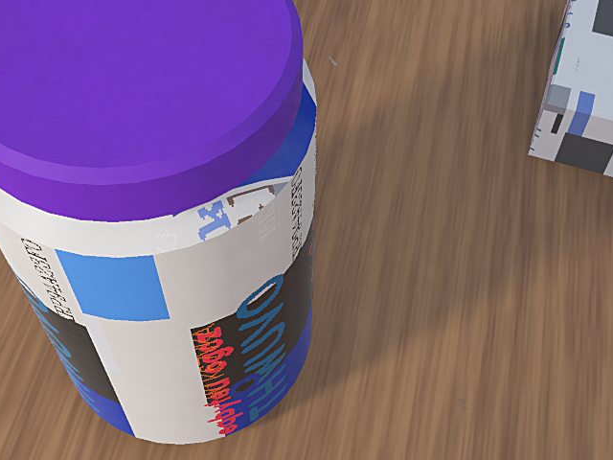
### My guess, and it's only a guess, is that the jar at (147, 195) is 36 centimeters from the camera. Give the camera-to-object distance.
about 14.8 centimeters

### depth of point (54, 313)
about 18.8 centimeters

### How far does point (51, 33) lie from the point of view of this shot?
about 16 centimeters

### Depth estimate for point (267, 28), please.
about 16.2 centimeters

